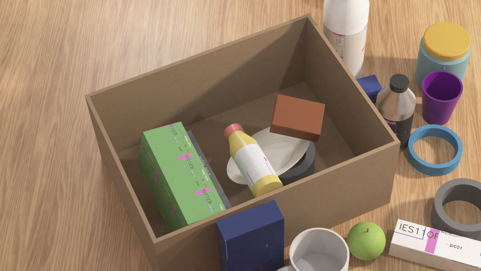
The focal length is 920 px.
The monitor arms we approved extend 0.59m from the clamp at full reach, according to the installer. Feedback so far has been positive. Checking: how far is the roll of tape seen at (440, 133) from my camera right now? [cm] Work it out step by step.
Actual size ≈ 9.0 cm
Endpoints: (408, 143), (461, 156)
Size in pixels = sqrt((461 - 408)^2 + (156 - 143)^2) = 55 px
Distance = focal length * actual size / size in pixels = 920 * 9.0 / 55 = 150.5 cm
